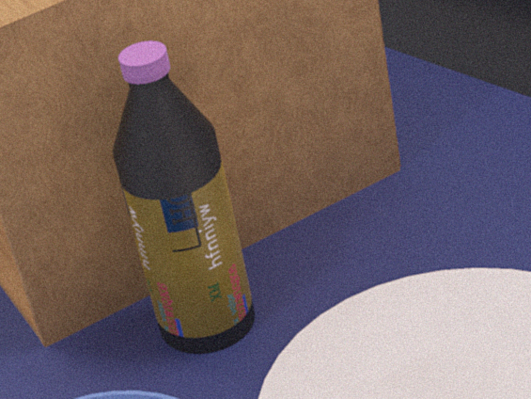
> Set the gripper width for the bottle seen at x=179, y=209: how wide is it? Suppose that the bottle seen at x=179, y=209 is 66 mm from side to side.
66 mm.
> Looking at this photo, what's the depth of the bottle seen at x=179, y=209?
828 mm.
